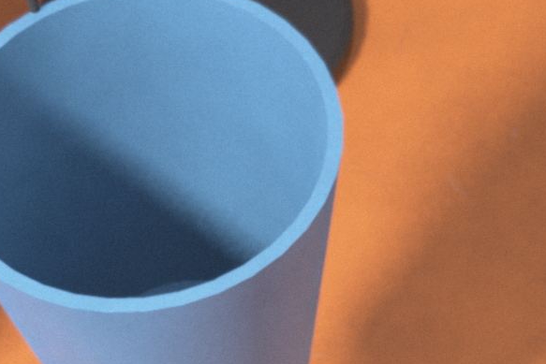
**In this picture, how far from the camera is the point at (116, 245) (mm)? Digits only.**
422

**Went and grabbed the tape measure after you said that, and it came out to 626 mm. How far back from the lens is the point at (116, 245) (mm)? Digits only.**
626

